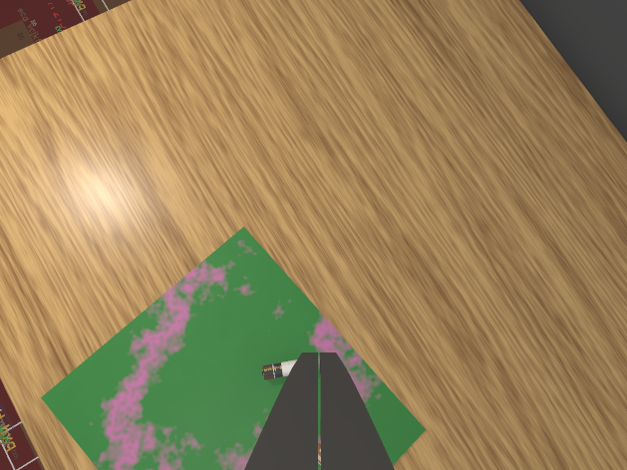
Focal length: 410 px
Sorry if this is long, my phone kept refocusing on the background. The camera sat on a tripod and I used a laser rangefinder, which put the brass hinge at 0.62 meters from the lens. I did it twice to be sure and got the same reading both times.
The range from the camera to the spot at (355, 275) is 0.455 meters.
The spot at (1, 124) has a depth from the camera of 0.455 meters.
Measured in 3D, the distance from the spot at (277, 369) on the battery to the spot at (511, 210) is 0.327 meters.
